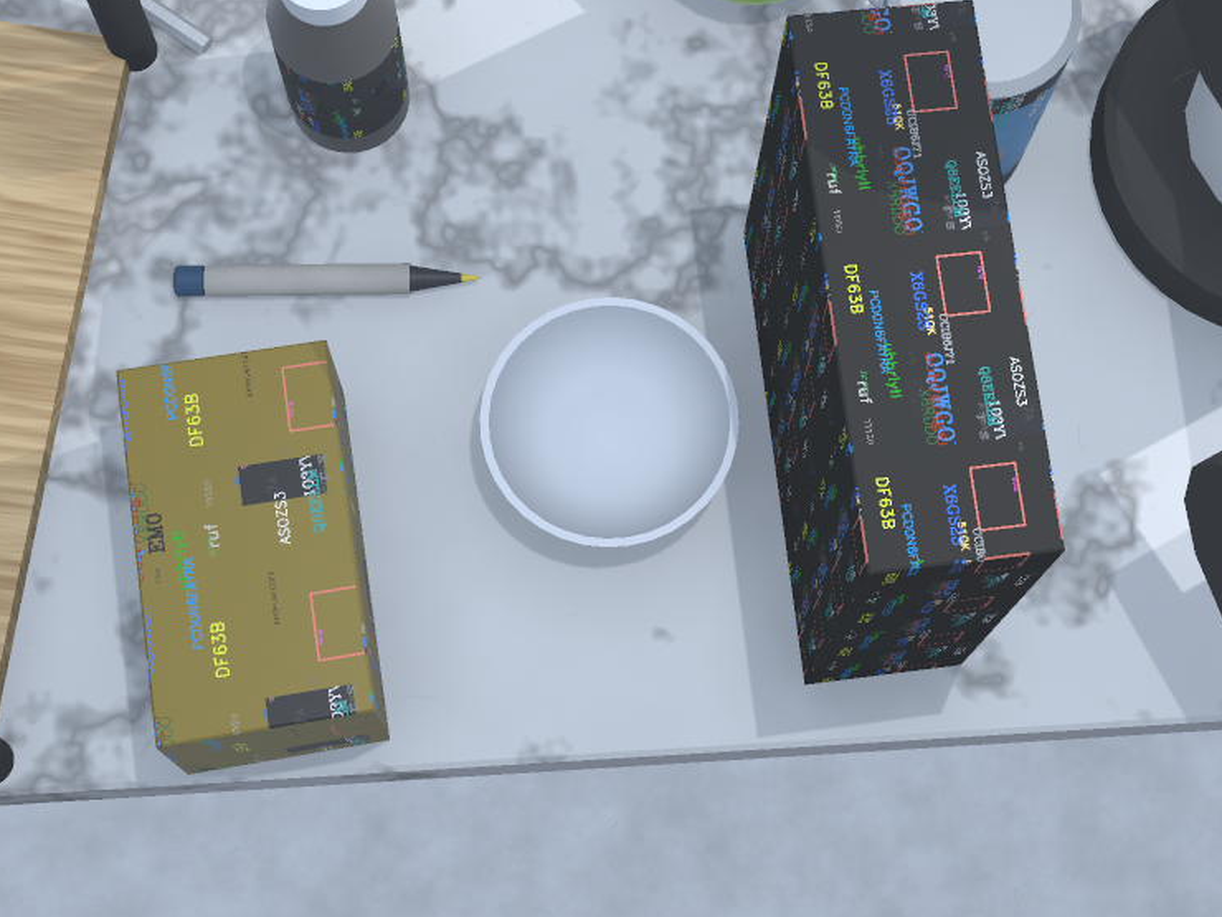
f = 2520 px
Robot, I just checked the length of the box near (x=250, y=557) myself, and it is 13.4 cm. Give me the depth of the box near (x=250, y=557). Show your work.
Actual size = 13.4 cm (your figure)
Opposite edges: (221, 355), (274, 758)
Size in pixels = √((274 − 221)² + (758 − 355)²) = 406 px
Distance from the camera = focal length × actual size ÷ size in pixels = 2520 × 13.4 ÷ 406 = 83.2 cm
